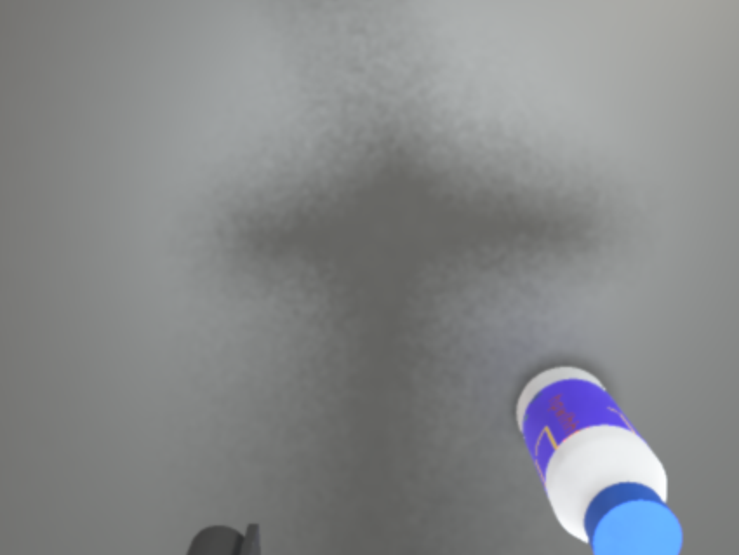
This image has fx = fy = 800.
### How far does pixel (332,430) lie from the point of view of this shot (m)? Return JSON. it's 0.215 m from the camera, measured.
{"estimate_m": 0.215}

